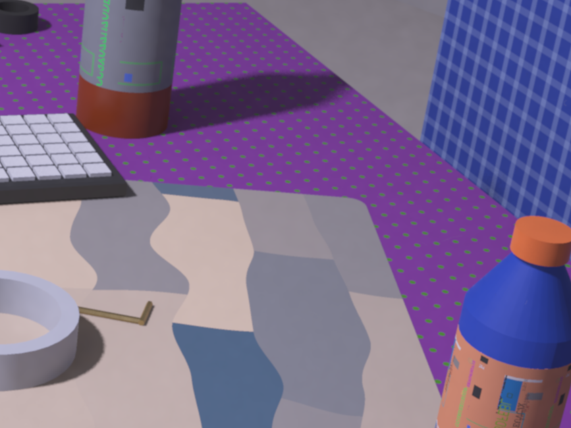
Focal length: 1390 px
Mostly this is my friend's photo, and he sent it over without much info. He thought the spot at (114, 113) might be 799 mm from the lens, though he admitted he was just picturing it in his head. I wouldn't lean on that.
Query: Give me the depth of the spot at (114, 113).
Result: around 1107 mm
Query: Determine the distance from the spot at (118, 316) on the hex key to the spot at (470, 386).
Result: around 247 mm
